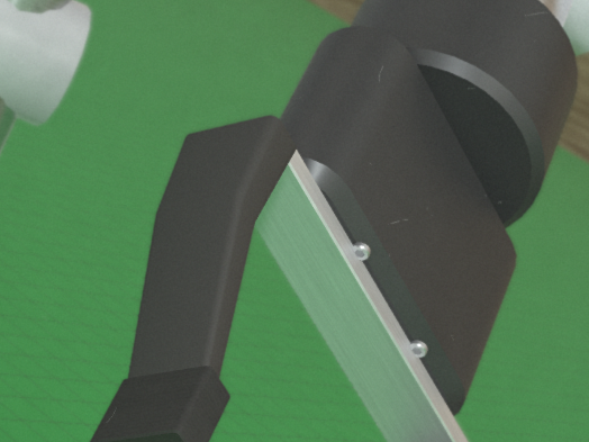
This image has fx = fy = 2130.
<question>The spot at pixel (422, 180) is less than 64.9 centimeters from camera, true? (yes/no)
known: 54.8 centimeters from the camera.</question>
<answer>yes</answer>
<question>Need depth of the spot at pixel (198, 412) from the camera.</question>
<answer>45.2 centimeters</answer>
